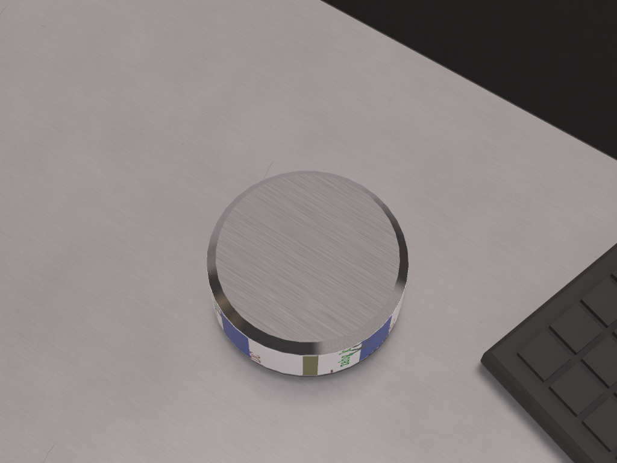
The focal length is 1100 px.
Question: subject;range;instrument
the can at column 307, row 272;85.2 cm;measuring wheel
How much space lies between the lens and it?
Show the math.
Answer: Distance = 85.2 cm (as stated)
So the depth is 85.2 cm.
